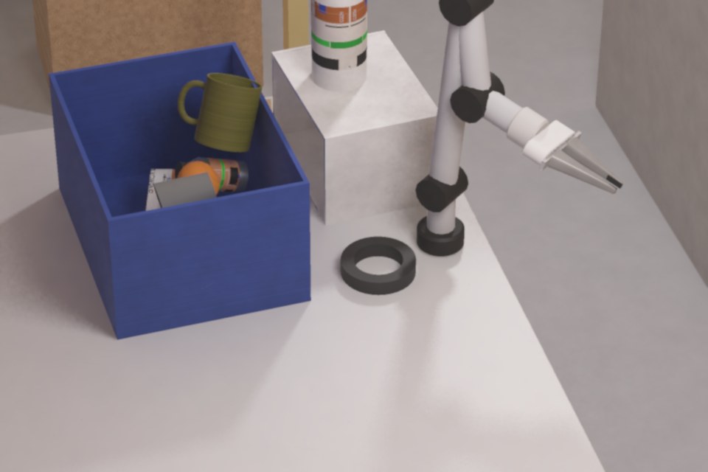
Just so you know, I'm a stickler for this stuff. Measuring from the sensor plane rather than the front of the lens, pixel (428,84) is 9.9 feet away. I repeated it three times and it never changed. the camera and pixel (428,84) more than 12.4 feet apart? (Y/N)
N.
